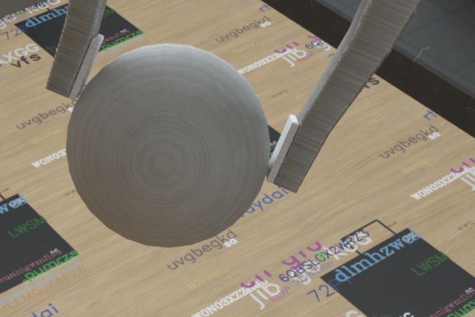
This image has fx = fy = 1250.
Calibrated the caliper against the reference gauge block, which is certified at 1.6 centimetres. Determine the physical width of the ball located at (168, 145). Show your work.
Distance ≈ 39.9 cm
Edge pixels: (96, 217), (240, 73)
Span in the image = √((240 - 96)² + (217 - 73)²) = 204 px
Physical span = distance × span in the image / focal length = 39.9 × 204 / 1250 = 6.5 cm
